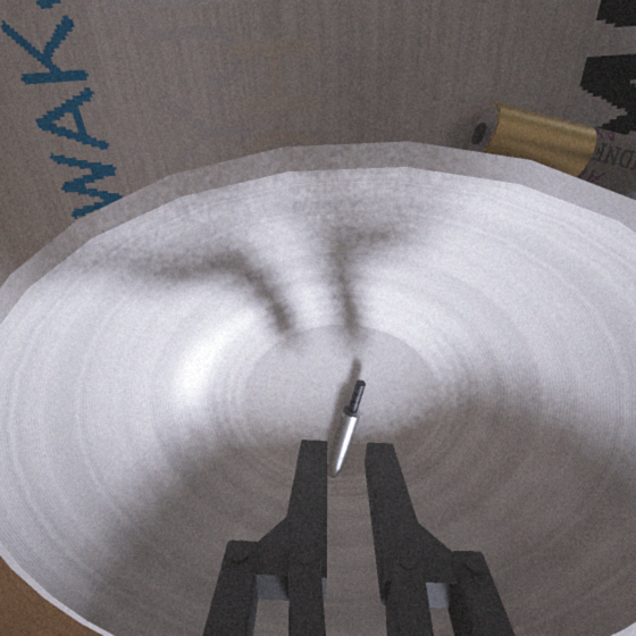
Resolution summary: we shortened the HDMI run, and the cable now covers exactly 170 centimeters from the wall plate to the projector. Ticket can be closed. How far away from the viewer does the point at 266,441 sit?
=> 14.1 centimeters
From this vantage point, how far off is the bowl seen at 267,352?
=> 12.1 centimeters
